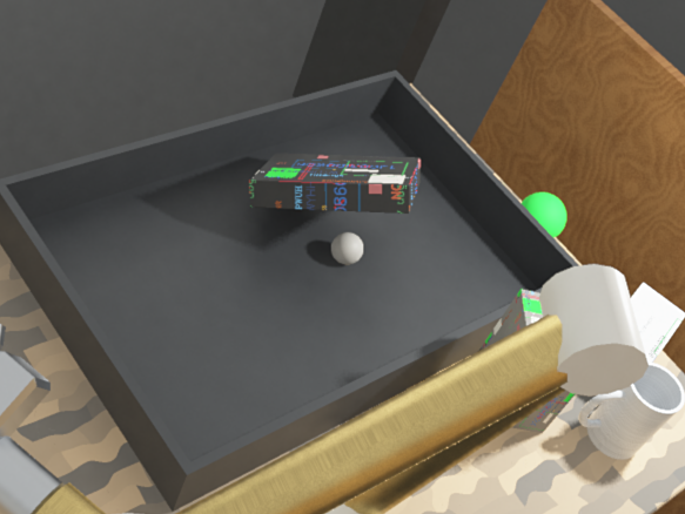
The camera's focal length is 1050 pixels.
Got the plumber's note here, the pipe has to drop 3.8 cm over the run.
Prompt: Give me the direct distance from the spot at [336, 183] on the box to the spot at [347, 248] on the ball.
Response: 9.9 cm.

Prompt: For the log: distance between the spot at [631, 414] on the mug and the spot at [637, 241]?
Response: 57.3 cm.

